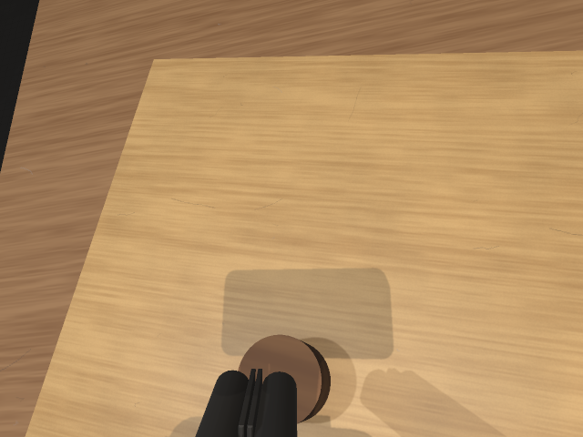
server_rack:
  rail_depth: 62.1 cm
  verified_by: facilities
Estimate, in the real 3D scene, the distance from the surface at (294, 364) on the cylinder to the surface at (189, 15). about 26.9 cm
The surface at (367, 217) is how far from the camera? about 23.1 cm
